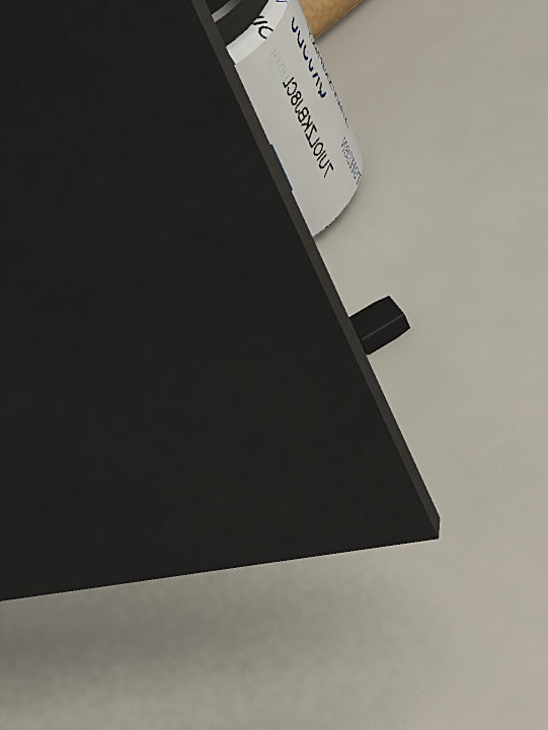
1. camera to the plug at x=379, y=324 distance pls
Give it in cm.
85.6
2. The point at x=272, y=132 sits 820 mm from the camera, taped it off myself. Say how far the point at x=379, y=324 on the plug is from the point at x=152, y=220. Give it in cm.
24.4
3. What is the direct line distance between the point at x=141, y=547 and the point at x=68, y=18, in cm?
18.9
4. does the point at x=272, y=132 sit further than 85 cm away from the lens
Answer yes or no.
No
